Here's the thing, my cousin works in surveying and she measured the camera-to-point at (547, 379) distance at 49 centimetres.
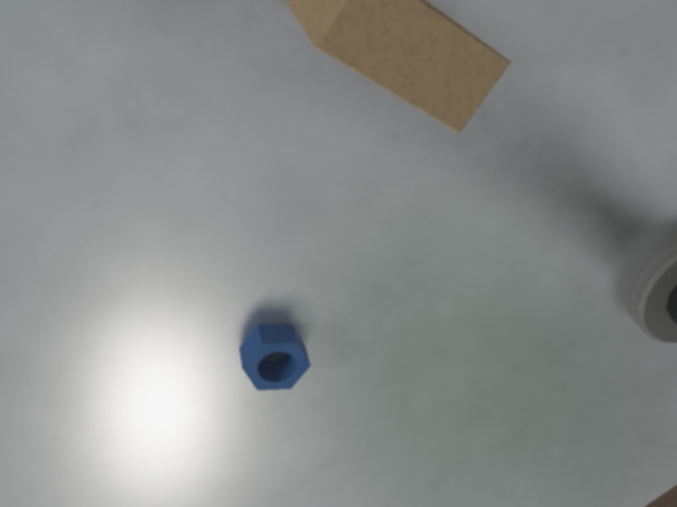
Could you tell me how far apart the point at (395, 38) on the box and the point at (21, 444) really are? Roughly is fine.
I get 32 centimetres.
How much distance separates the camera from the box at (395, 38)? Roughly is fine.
27 centimetres from the camera.
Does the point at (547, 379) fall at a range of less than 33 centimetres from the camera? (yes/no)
no
